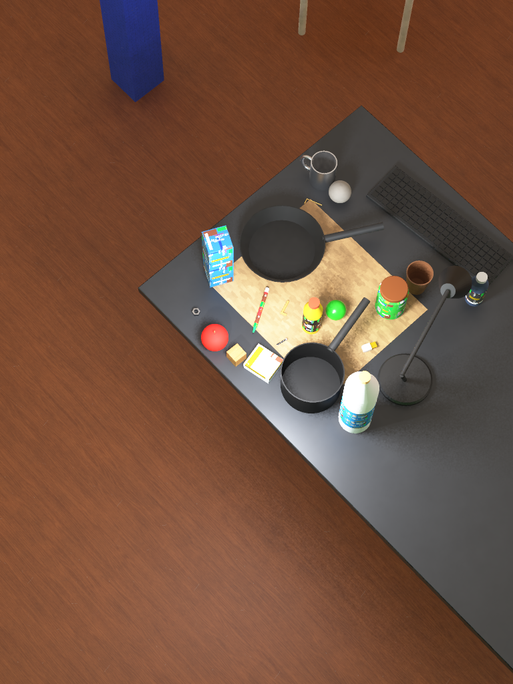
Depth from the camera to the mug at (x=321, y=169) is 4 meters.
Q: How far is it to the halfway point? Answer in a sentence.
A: It works out to 2 meters.
